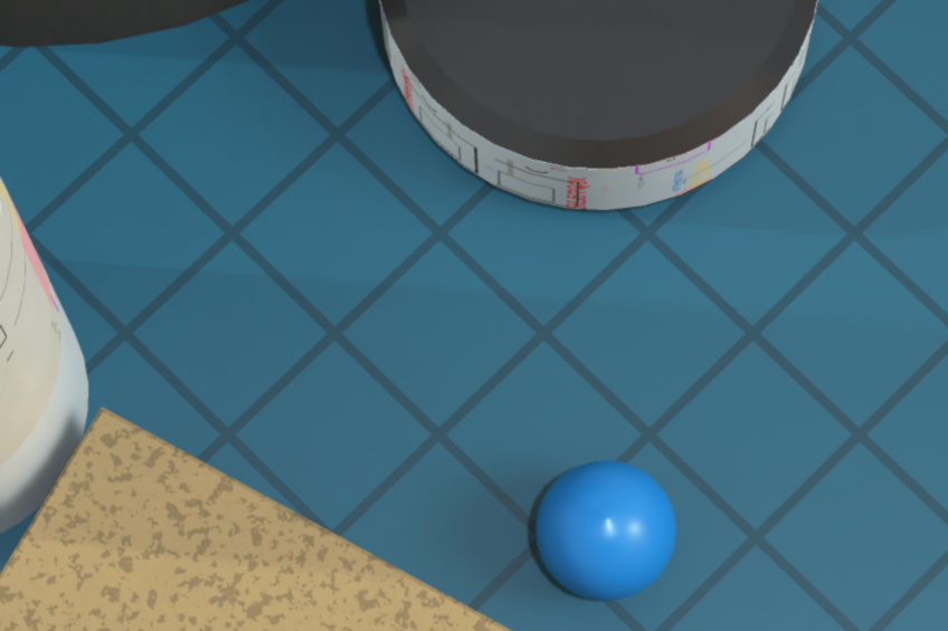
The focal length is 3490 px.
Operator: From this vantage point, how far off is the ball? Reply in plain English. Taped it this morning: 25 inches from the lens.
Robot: The answer is 25 inches.
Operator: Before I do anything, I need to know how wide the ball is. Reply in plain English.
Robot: 1 inch wide.
